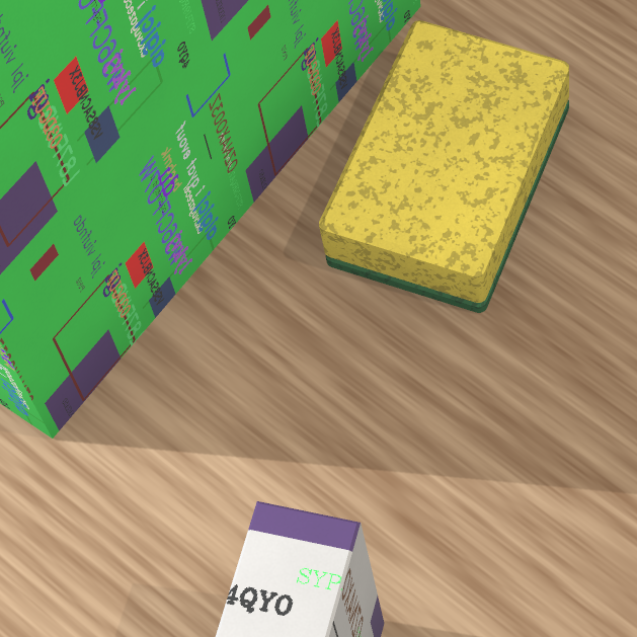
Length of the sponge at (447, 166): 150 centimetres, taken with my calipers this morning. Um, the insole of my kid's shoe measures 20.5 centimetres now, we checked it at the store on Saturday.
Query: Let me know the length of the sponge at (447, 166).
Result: I think there's been a mix-up: it looks like 8.9 centimetres, not 150 centimetres.
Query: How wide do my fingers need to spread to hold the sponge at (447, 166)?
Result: The sponge at (447, 166): about 5.9 centimetres.
